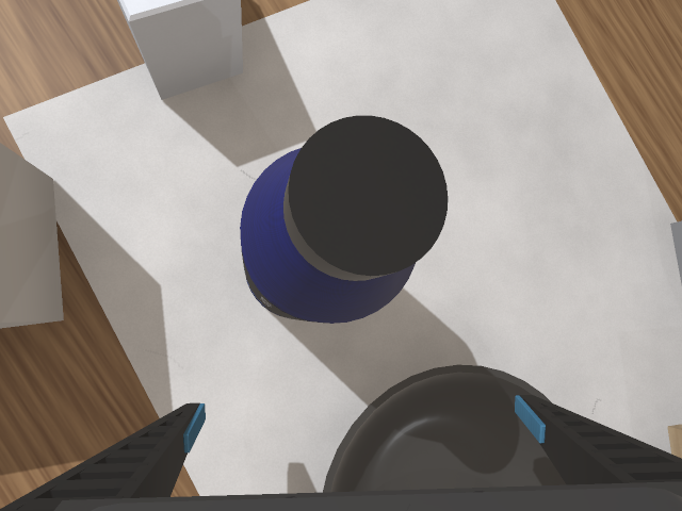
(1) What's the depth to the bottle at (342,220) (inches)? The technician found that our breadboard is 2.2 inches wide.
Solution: 3.3 inches
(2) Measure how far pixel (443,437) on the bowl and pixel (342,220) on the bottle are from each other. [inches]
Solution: 6.4 inches
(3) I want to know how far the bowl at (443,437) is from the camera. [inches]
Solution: 8.4 inches
